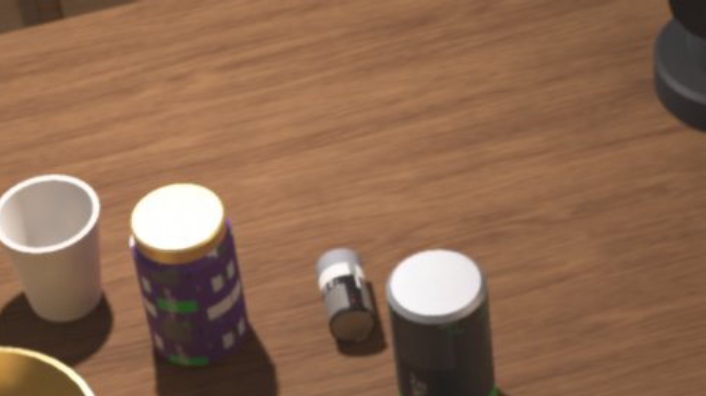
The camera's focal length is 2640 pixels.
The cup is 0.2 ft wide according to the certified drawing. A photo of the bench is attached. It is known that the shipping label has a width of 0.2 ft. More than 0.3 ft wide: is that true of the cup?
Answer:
No.
